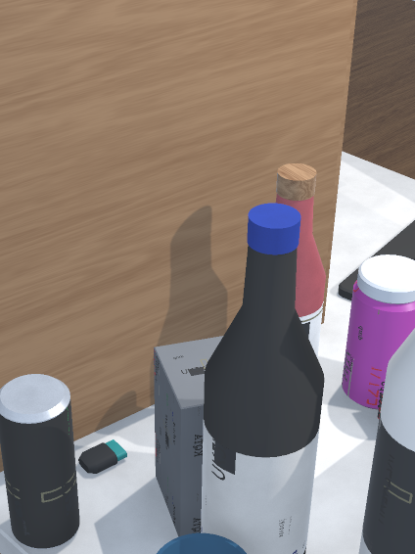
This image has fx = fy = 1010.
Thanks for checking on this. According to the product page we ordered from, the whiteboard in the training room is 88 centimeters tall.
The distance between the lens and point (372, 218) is 119.7 centimeters.
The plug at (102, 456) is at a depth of 82.4 centimeters.
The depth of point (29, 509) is 72.5 centimeters.
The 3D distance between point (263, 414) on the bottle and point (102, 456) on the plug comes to 25.6 centimeters.
